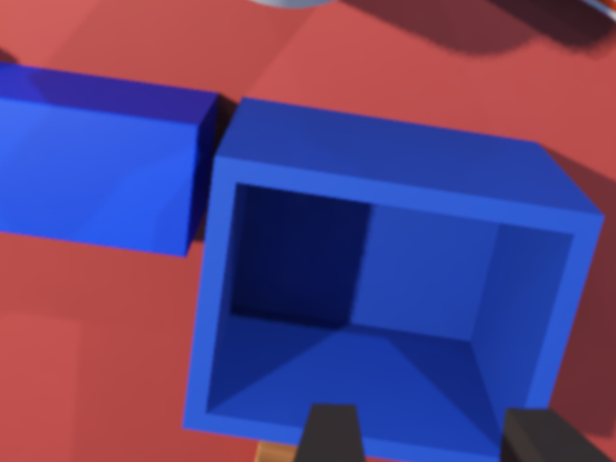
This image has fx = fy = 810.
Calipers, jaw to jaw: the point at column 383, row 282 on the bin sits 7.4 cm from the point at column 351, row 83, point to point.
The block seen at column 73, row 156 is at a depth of 23.7 cm.
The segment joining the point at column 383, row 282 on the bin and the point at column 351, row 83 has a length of 7.4 cm.
